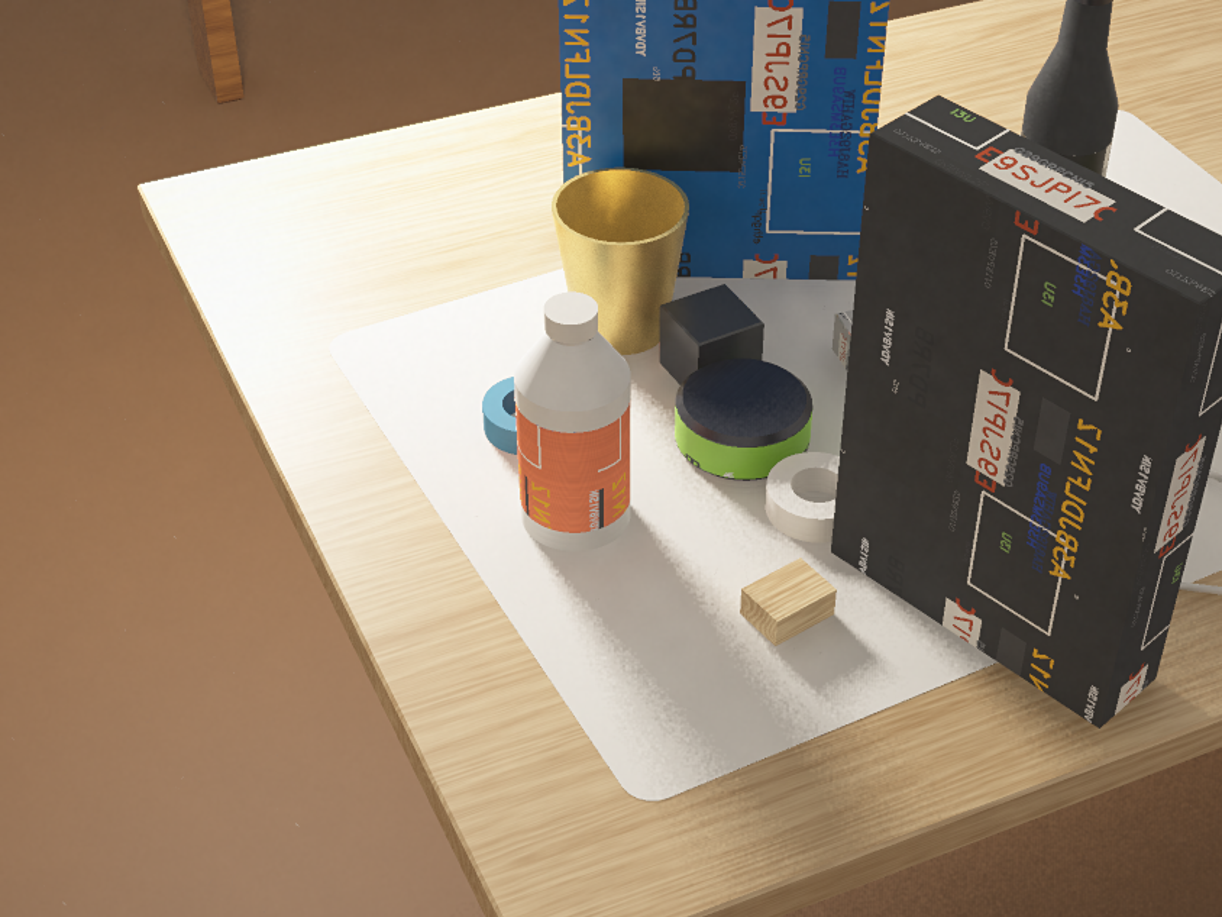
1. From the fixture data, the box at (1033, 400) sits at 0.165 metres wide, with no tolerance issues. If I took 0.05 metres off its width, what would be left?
Going by the figure you gave, it's 0.115 metres.
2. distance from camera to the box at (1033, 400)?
It's 0.83 metres away.
